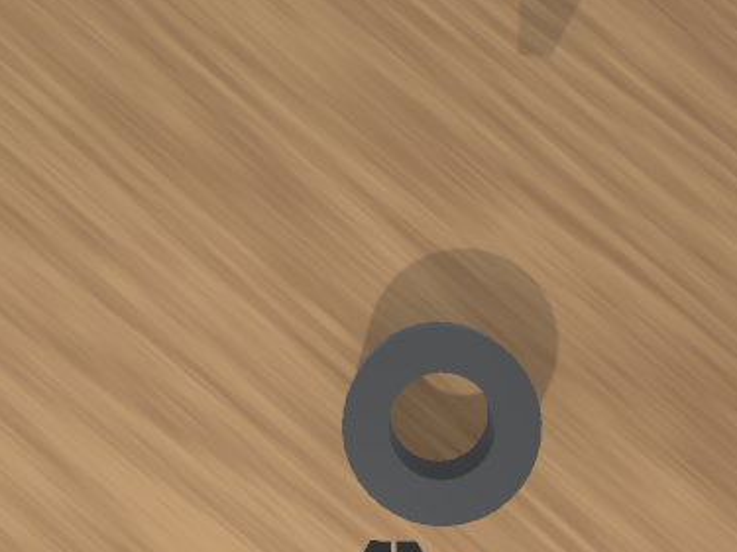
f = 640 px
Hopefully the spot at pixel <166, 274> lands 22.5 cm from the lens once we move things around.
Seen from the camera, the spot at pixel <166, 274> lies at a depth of 21.4 cm.
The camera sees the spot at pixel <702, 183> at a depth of 20.2 cm.
